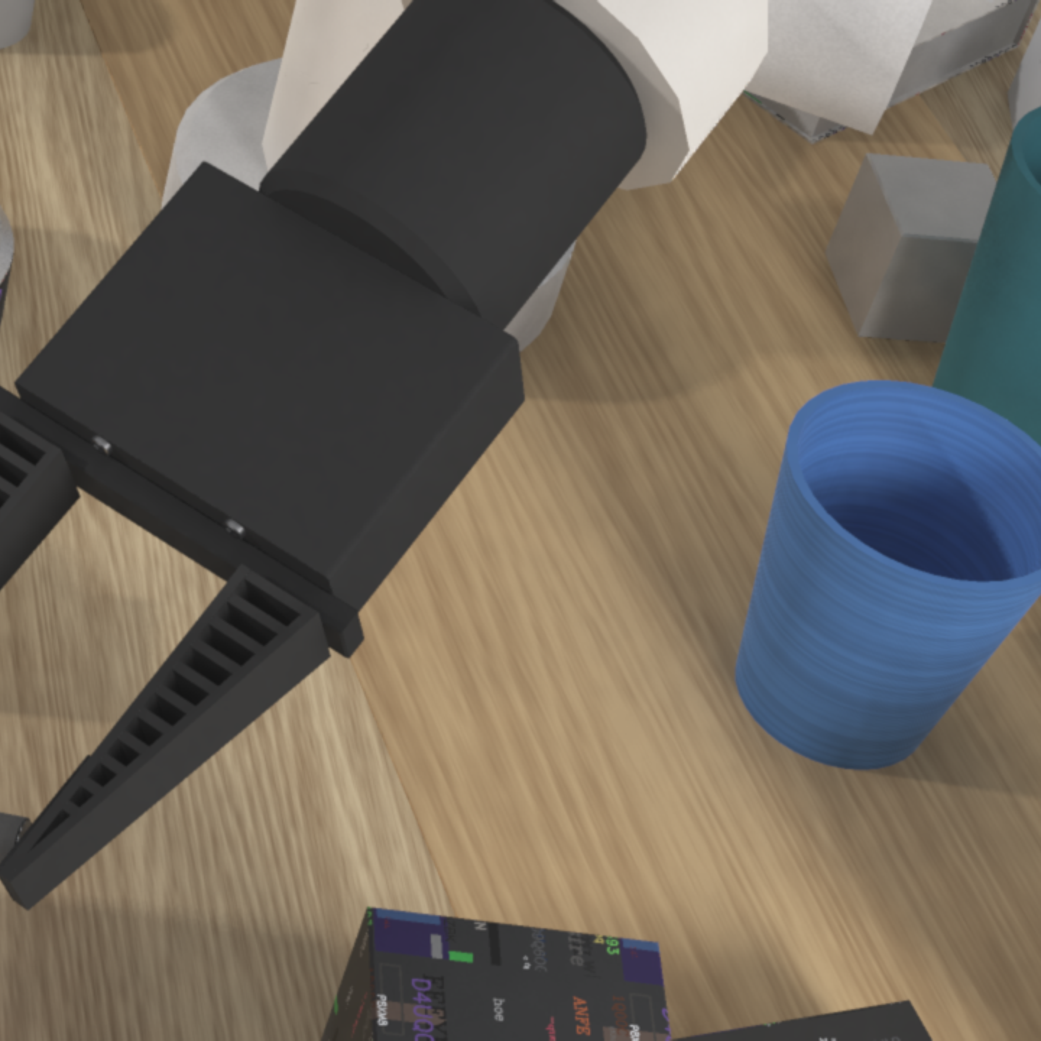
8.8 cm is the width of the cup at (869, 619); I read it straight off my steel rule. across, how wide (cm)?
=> 8.8 cm
